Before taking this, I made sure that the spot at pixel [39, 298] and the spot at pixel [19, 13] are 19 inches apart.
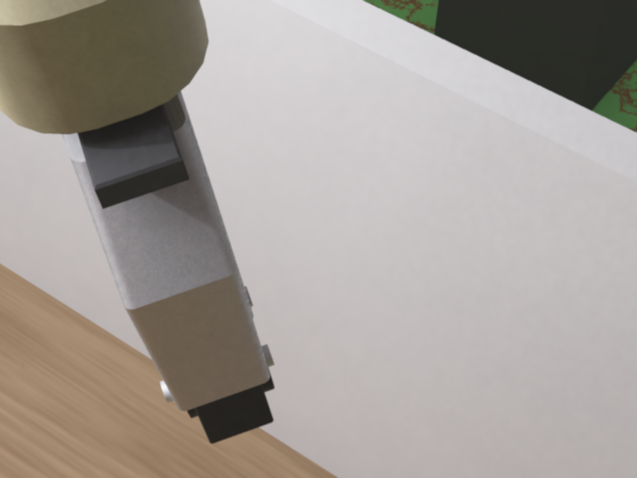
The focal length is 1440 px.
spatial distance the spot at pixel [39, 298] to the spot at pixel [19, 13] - 19 inches
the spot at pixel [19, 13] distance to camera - 7 inches
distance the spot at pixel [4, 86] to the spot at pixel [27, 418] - 17 inches
